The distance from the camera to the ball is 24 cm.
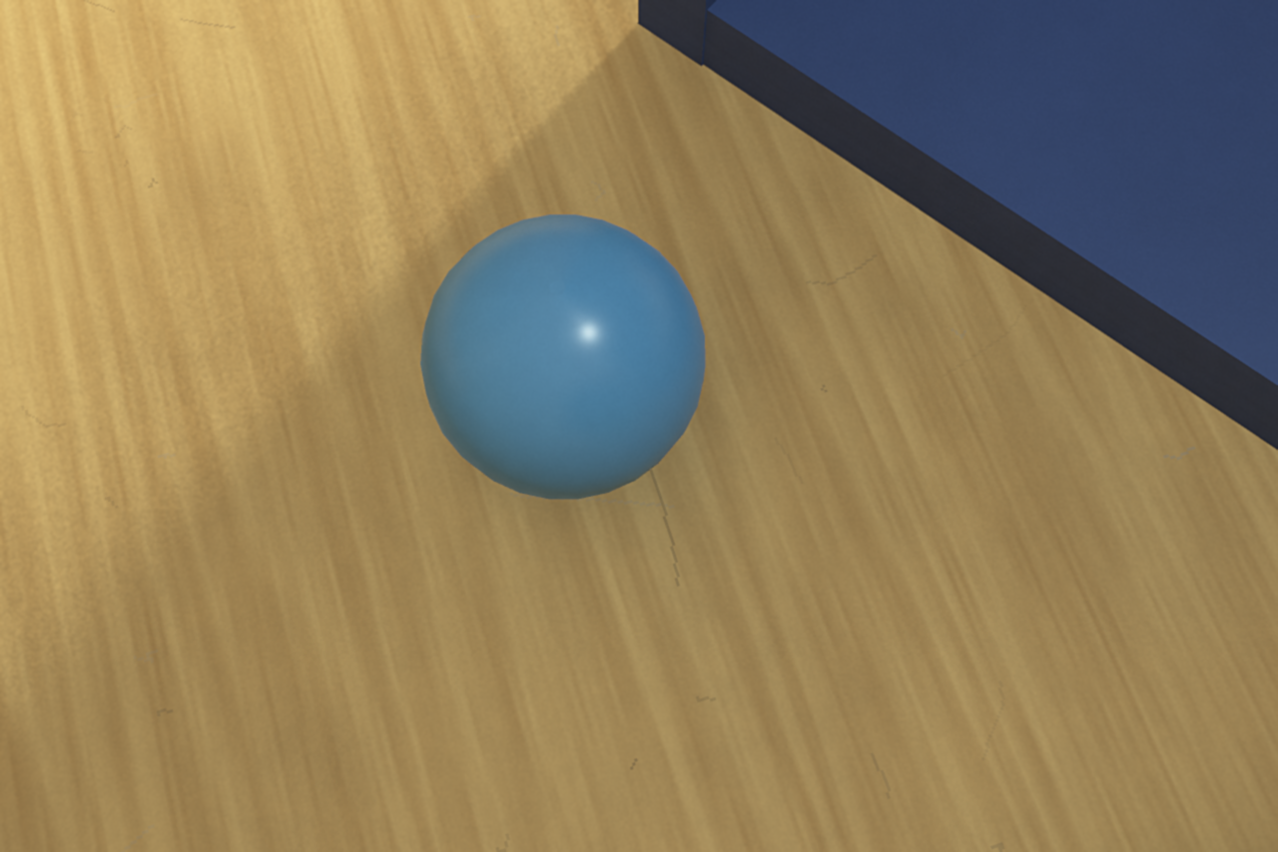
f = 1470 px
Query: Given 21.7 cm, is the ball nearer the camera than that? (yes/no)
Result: no
